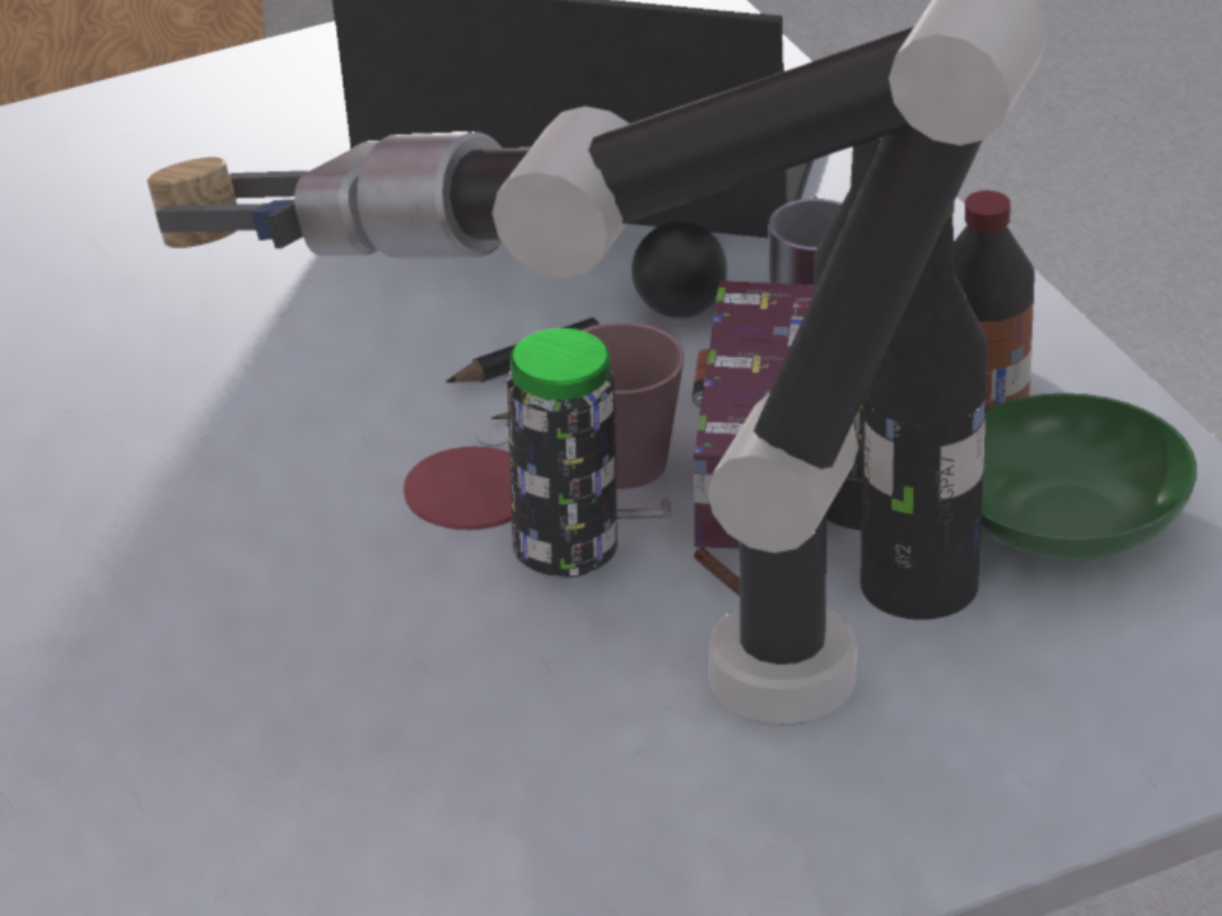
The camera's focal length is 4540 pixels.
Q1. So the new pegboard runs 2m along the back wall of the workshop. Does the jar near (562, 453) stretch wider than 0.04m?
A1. Yes

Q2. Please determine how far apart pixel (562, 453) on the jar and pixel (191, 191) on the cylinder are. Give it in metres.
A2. 0.29

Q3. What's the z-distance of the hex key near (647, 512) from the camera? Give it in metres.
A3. 2.95

